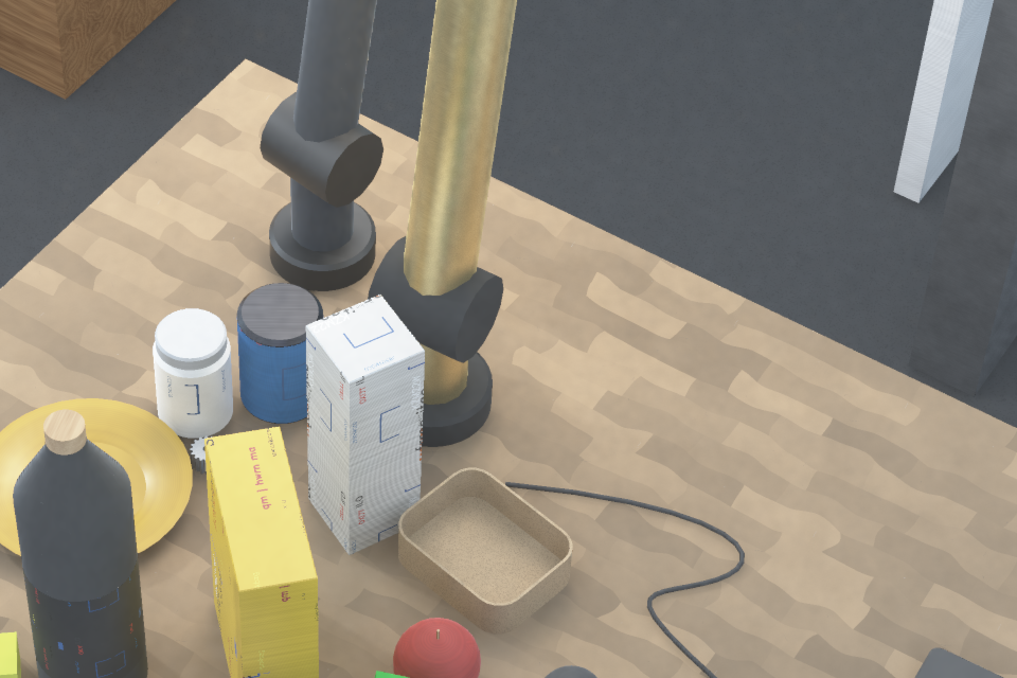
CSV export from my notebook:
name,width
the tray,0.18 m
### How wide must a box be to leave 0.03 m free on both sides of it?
0.24 m

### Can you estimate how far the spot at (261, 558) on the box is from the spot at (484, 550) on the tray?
~0.42 m

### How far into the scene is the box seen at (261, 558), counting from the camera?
~2.62 m

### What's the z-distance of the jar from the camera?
~2.98 m

